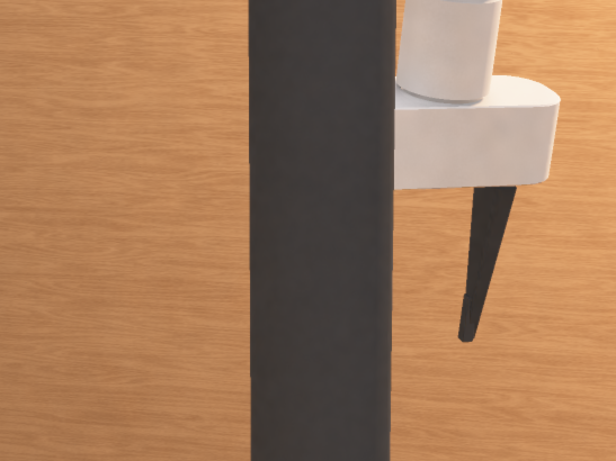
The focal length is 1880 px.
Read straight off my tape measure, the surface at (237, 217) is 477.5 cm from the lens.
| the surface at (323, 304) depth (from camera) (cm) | 70.6 |
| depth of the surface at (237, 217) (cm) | 477.5 |
